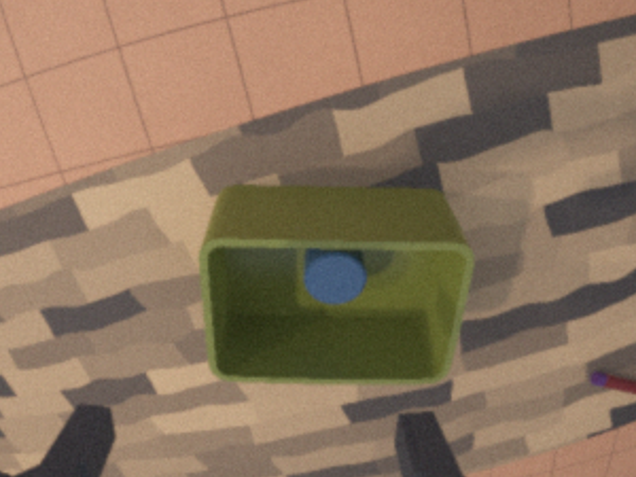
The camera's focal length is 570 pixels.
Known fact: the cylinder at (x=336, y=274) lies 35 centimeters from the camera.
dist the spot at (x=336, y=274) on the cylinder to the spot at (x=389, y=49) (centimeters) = 14
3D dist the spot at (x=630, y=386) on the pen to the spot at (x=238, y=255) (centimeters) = 36
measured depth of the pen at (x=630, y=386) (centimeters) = 44
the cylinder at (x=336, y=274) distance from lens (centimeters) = 35
